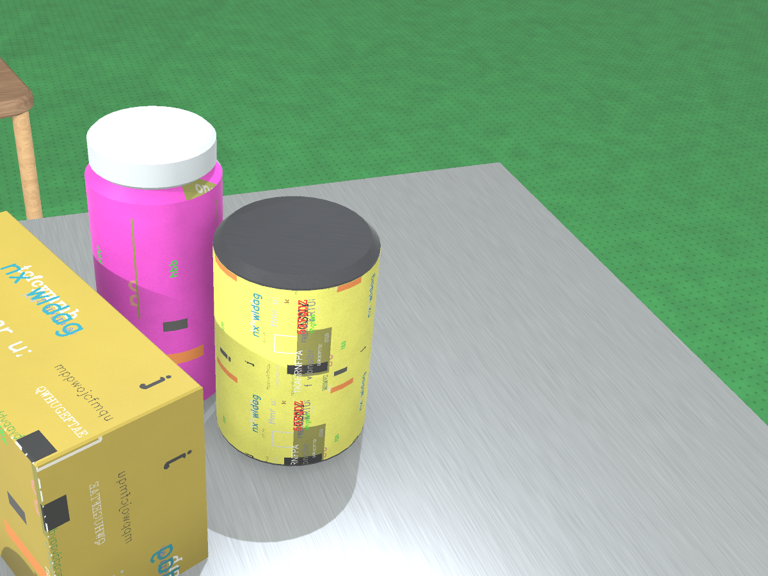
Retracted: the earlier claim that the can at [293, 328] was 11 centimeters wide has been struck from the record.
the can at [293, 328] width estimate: 7.1 centimeters
